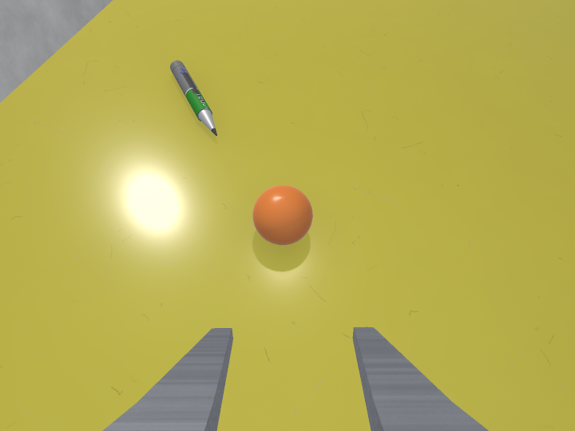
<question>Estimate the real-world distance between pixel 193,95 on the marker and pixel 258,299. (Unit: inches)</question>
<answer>7.5 in</answer>
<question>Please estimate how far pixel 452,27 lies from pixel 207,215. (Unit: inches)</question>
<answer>14.7 in</answer>
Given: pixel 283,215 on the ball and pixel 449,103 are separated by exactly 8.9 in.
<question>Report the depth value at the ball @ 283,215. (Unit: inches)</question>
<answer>8 in</answer>
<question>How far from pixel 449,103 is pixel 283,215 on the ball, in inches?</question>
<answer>8.9 in</answer>
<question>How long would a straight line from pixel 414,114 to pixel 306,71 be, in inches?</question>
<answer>4.6 in</answer>
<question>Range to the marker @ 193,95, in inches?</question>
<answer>11.7 in</answer>
